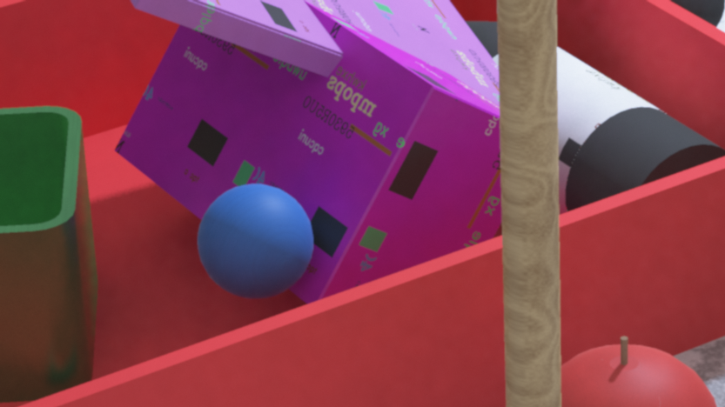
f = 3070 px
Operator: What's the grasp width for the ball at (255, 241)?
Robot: approx. 0.042 m
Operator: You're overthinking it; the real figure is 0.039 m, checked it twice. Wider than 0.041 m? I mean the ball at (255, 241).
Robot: no
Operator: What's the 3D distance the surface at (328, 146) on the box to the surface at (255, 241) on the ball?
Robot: approx. 0.056 m
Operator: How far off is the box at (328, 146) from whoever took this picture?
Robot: approx. 1.074 m
